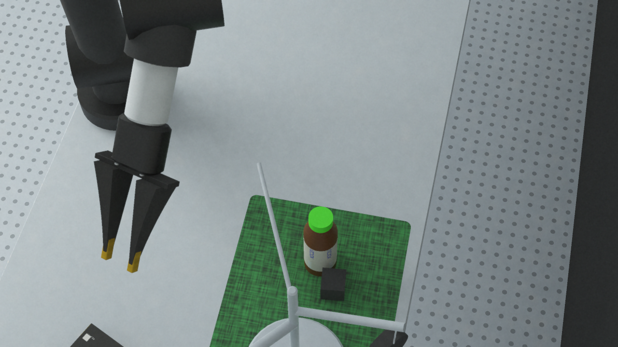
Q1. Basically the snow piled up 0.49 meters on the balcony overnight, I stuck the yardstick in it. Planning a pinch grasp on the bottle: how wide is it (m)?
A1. 0.04 meters

